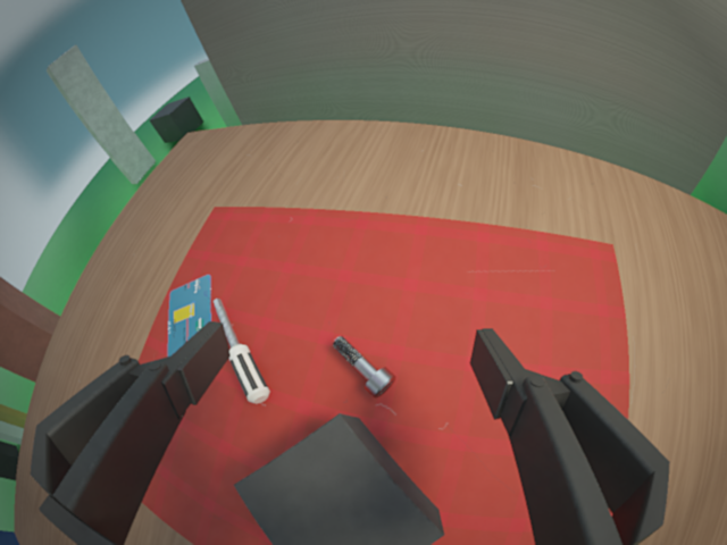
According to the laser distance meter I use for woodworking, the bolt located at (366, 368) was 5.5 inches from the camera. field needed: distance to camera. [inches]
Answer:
The depth at the bolt located at (366, 368) is 5.5 inches.
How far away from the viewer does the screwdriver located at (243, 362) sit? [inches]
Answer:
The screwdriver located at (243, 362) is at a depth of 5.9 inches.
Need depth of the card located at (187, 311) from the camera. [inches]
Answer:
The card located at (187, 311) has a depth from the camera of 7.5 inches.
